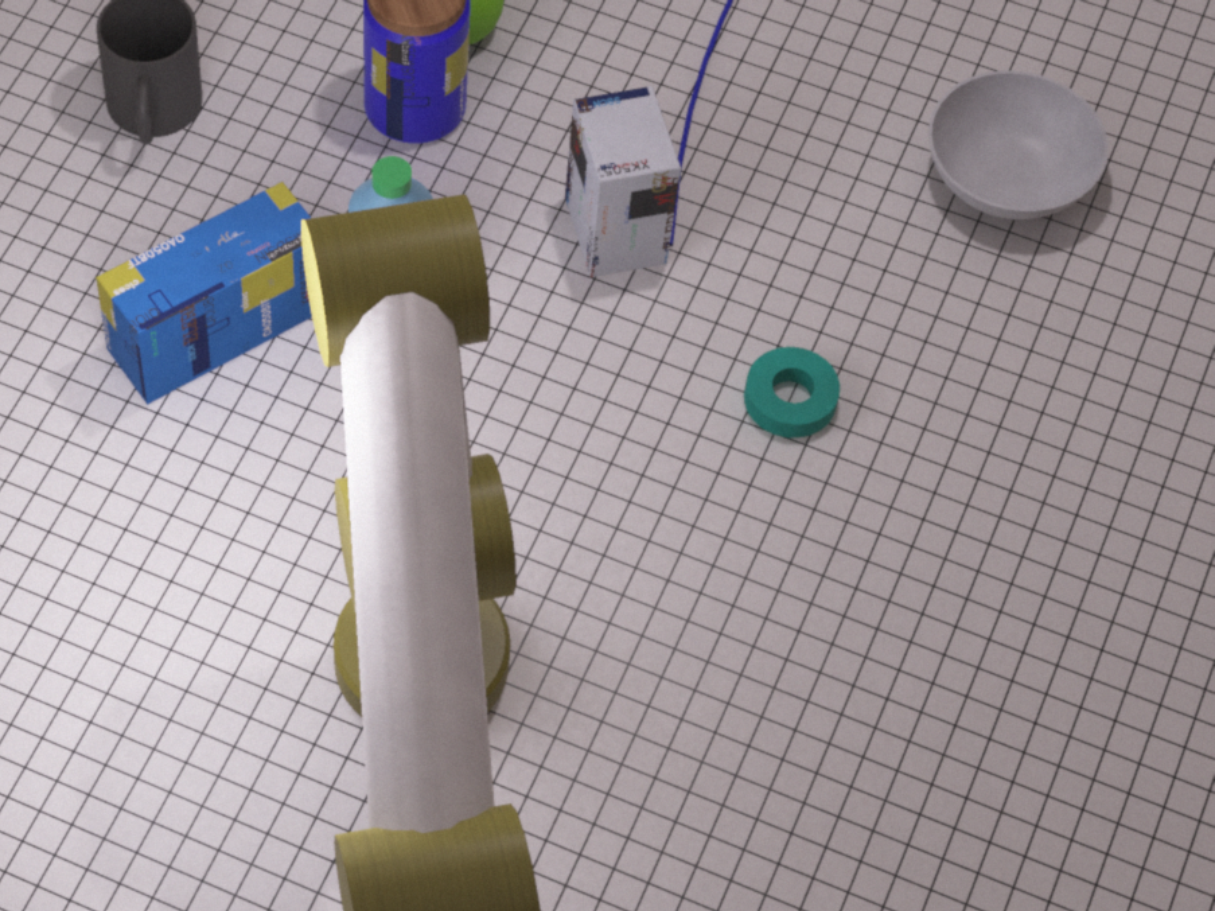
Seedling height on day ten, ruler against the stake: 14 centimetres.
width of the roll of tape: 7 centimetres
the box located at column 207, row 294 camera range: 206 centimetres
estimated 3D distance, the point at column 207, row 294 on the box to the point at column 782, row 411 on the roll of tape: 44 centimetres
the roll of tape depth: 210 centimetres
